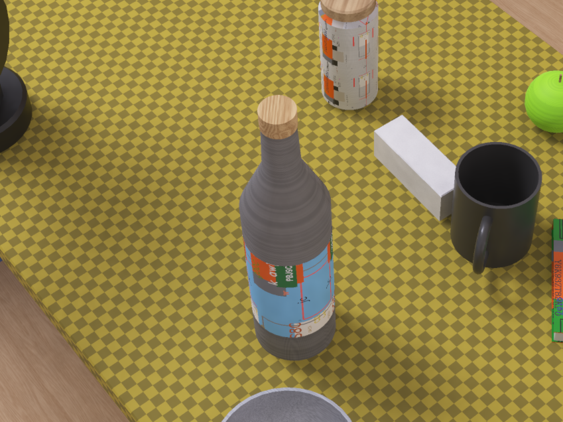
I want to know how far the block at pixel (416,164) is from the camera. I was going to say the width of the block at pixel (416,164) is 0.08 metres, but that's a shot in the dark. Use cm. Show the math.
Physical span ≈ 5.0 cm
Endpoints: (401, 183), (436, 148)
Apparent span = √((436 − 401)² + (183 − 148)²) = 49 px
Focal length ≈ 1270 px
Depth = focal length × physical span ÷ apparent span = 1270 × 5.0 ÷ 49 = 129.6 cm
